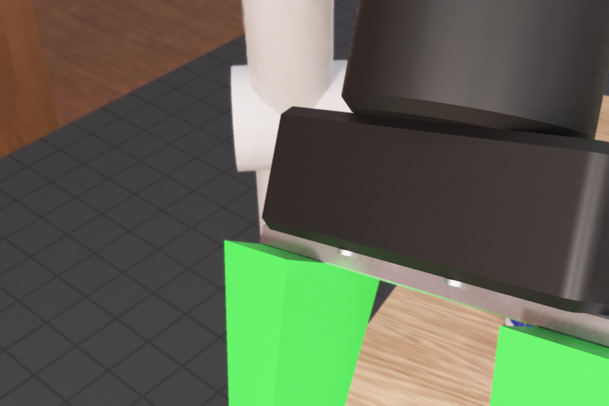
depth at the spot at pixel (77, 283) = 24in
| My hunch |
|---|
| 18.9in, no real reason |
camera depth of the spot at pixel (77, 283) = 24in
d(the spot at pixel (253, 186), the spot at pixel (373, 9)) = 19.3in
